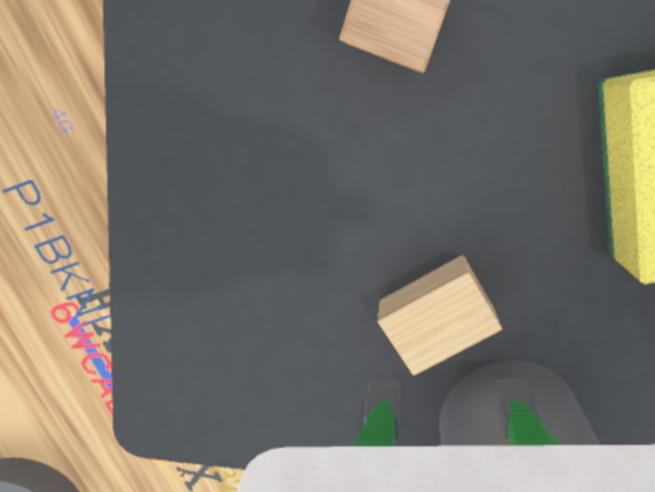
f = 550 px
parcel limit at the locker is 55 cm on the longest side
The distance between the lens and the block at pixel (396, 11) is 20.4 cm.
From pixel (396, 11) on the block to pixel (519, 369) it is 18.5 cm.
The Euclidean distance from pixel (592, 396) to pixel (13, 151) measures 32.1 cm.
